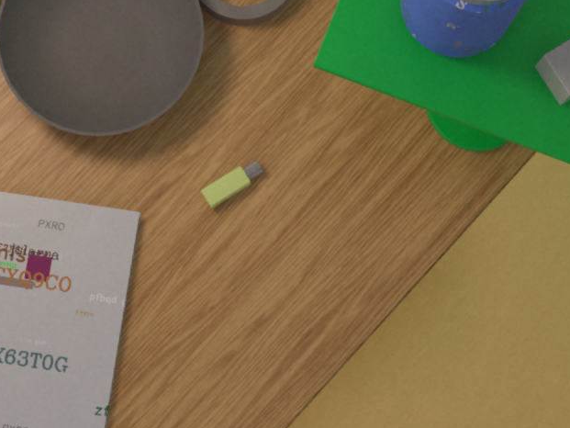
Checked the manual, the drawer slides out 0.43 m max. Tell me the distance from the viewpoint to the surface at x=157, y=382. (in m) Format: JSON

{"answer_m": 1.29}

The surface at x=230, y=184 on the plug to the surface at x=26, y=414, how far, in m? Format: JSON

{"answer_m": 0.27}

